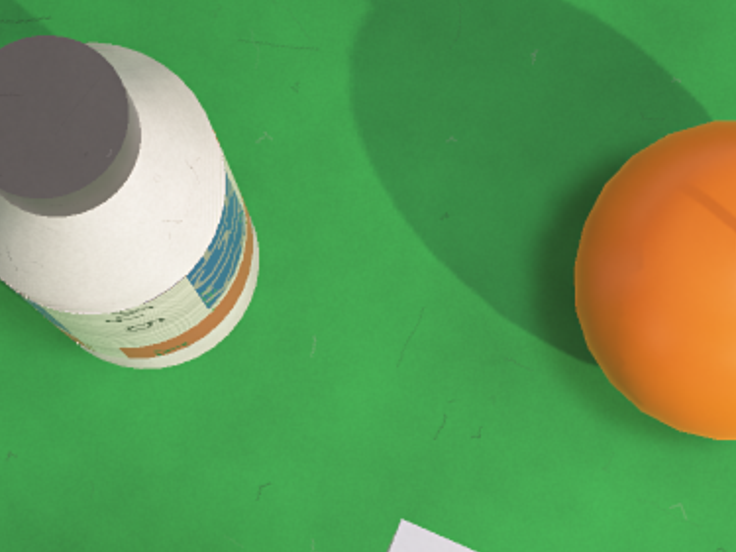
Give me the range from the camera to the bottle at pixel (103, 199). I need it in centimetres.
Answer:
31.8
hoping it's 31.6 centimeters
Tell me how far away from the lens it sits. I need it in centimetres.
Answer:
31.8
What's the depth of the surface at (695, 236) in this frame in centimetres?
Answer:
35.3
